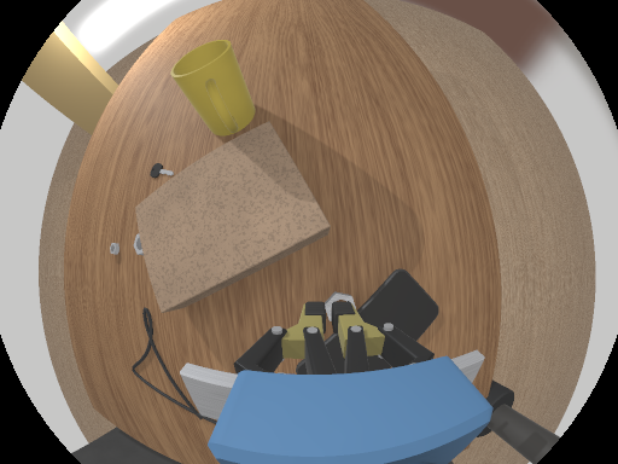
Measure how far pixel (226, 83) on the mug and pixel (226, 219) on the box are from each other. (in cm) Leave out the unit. 13.7
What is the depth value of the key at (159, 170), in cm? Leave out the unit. 21.6
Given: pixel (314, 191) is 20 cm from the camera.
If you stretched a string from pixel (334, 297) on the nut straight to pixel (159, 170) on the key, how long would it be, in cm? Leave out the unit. 26.9
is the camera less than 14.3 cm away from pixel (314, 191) No
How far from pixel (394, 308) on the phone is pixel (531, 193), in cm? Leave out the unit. 197.1
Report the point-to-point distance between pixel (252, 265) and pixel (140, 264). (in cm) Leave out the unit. 17.9
